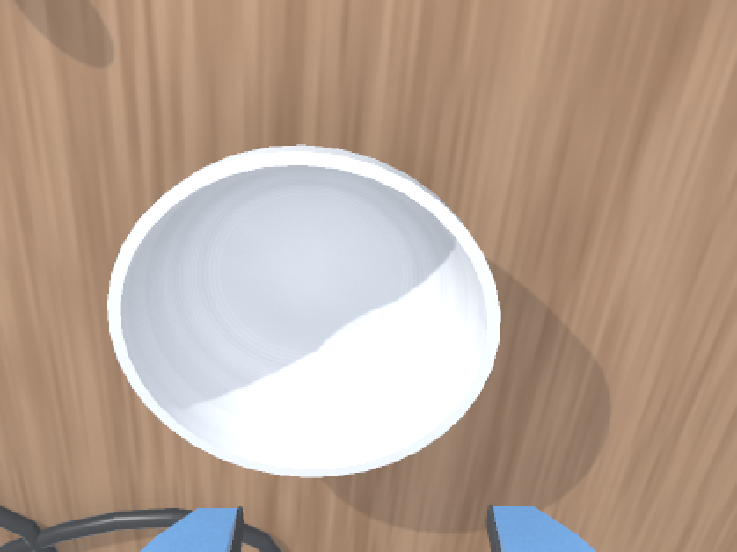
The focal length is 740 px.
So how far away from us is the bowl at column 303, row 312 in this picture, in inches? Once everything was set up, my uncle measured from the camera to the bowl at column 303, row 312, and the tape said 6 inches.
That's 6 inches.

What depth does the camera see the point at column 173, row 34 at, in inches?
That's 5 inches.

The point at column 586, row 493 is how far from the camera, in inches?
The depth is 7.2 inches.

